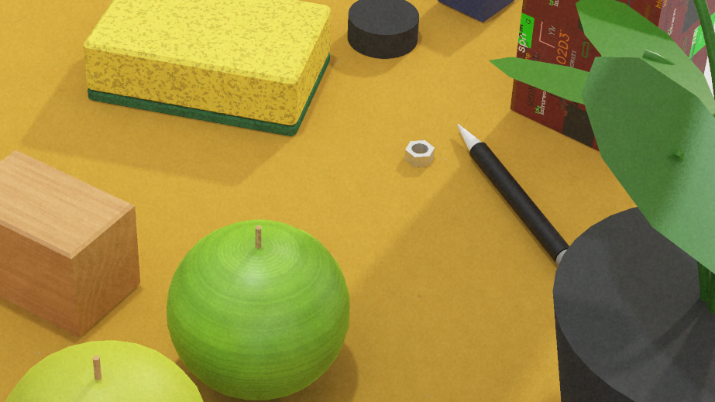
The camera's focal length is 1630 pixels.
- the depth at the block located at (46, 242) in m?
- 0.687 metres
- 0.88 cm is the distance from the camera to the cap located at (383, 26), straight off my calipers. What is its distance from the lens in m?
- Roughly 0.877 metres. The 0.88 cm figure must have the wrong number or unit.
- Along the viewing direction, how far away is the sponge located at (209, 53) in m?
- 0.818 metres
